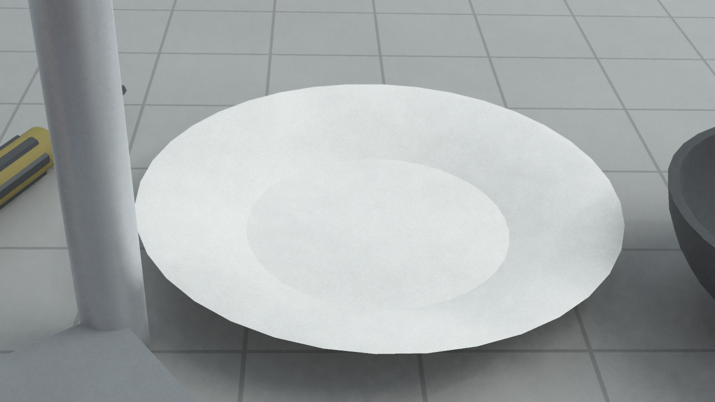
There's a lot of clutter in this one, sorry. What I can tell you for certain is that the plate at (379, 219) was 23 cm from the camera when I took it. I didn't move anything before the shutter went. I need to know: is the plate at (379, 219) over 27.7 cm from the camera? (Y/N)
N

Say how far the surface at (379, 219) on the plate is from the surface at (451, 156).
3.2 cm

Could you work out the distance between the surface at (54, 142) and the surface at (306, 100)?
10.3 cm

